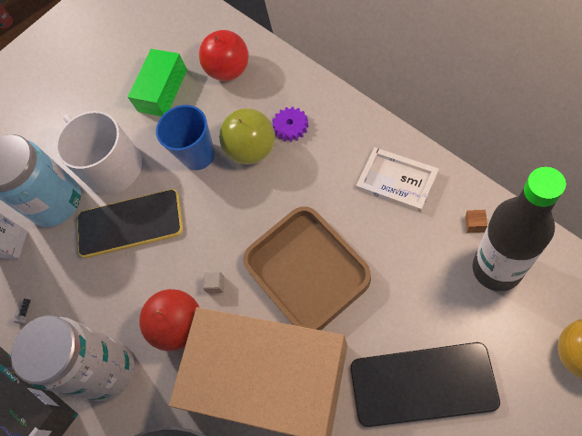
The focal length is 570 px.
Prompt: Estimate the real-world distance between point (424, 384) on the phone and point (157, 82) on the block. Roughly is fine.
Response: 22 inches

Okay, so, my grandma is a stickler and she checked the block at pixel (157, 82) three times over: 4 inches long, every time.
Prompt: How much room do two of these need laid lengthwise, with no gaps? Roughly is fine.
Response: 8 inches

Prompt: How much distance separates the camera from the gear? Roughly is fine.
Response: 32 inches

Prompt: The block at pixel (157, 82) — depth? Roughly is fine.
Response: 33 inches

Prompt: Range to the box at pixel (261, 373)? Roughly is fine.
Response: 25 inches

